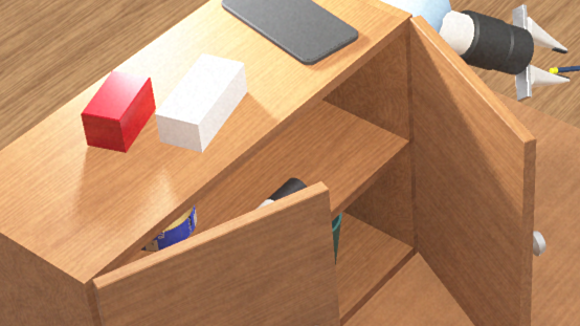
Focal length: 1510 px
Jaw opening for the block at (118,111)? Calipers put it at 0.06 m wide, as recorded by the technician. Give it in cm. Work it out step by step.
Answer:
Real span: about 6.0 cm (from the question)
So the width is 6.0 cm.
